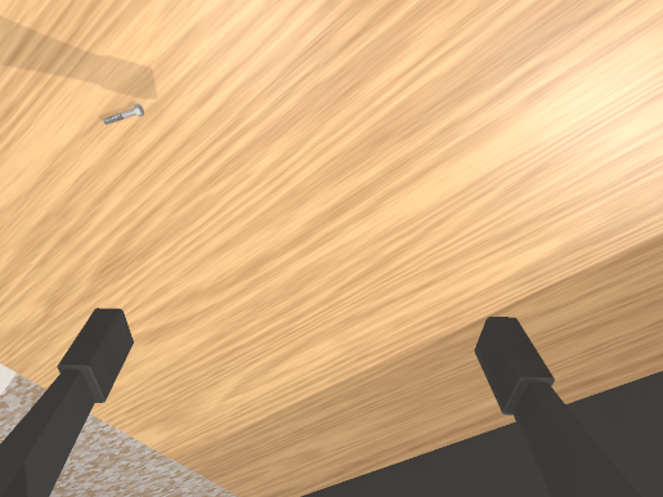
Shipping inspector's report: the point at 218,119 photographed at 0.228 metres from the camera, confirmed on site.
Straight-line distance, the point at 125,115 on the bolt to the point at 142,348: 0.209 metres.
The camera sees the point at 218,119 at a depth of 0.228 metres.
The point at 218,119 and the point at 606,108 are 0.228 metres apart.
